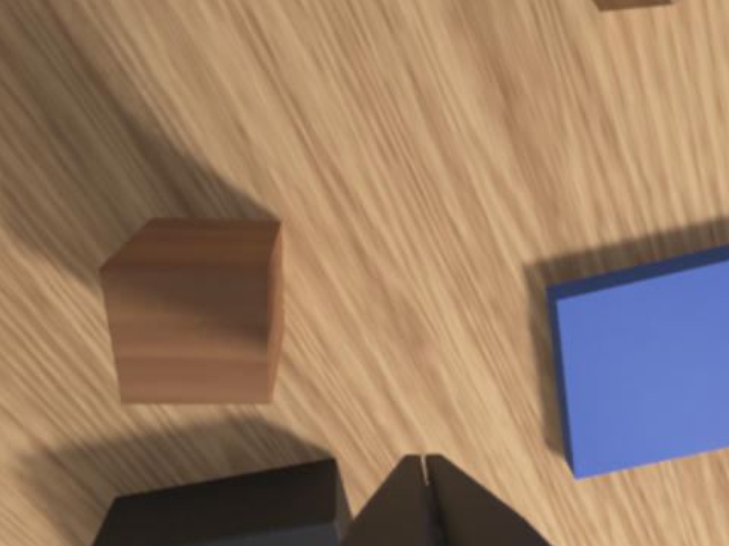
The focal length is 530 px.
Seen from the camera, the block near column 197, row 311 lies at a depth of 11.5 cm.
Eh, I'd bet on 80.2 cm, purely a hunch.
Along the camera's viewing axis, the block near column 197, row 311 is 11.5 cm out.
